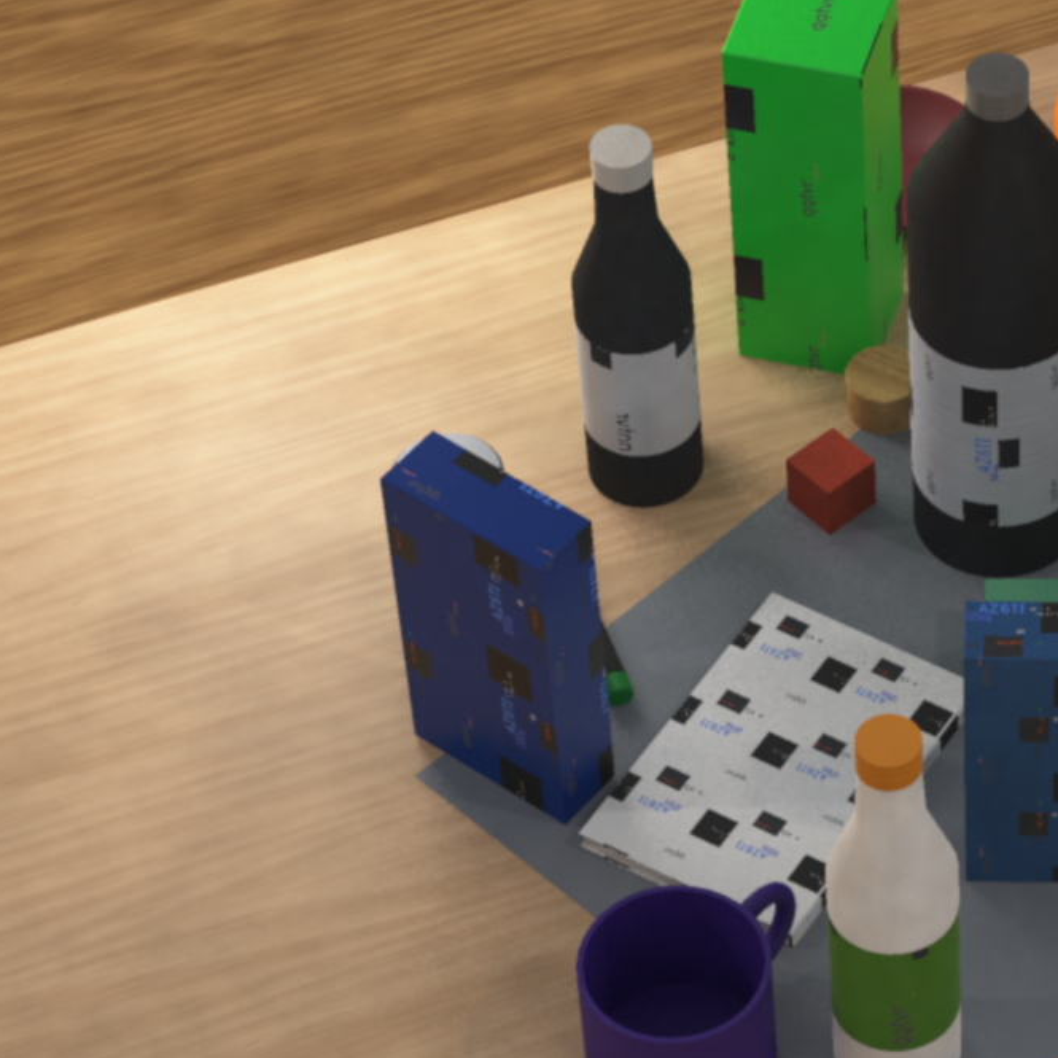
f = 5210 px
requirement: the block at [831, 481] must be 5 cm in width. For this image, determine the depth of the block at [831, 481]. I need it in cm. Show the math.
Real size ≈ 4.7 cm
Edges: (794, 506), (867, 455)
Apparent size = √((867 − 794)² + (506 − 455)²) = 89 px
Distance = focal length × real size / apparent size = 5210 × 4.7 / 89 = 275.1 cm
